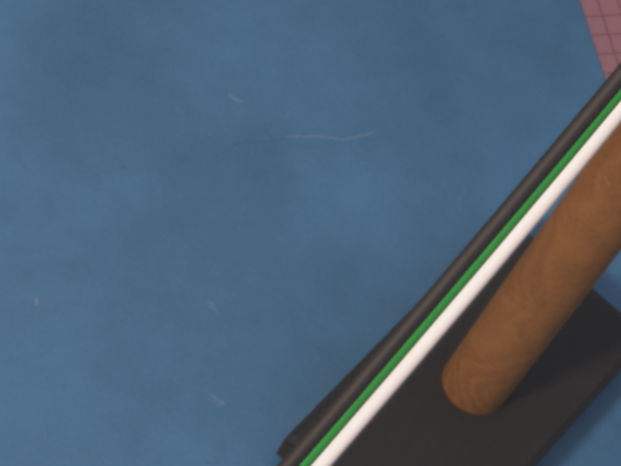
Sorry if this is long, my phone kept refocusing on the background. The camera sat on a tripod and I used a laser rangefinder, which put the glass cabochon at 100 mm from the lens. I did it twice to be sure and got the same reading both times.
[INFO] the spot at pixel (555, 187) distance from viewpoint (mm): 466
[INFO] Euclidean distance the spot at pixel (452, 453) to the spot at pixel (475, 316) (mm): 45
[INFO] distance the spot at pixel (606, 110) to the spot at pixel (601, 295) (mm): 324
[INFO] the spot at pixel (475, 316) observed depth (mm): 719
